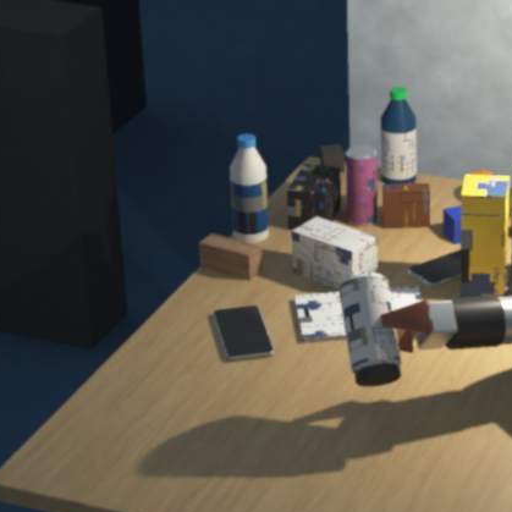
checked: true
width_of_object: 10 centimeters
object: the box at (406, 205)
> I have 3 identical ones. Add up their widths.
It works out to 30 centimeters.
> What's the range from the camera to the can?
404 centimeters from the camera.
